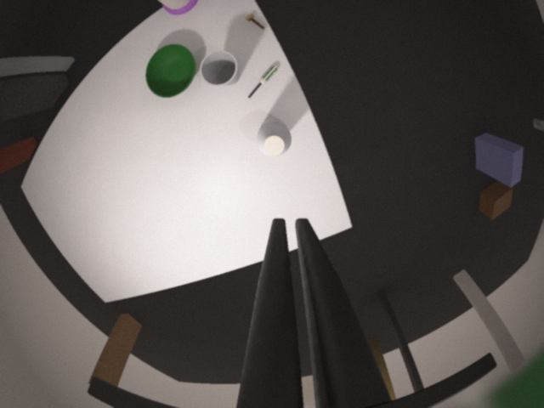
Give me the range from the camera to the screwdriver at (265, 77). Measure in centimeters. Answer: Its depth is about 40.8 cm.
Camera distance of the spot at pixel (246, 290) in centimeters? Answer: I'd say 191.1 cm.
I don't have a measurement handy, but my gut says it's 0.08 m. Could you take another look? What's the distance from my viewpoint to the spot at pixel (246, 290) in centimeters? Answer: Estimated at 191.1 cm.
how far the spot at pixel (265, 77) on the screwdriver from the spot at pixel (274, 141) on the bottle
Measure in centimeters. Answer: Close to 20.6 cm.
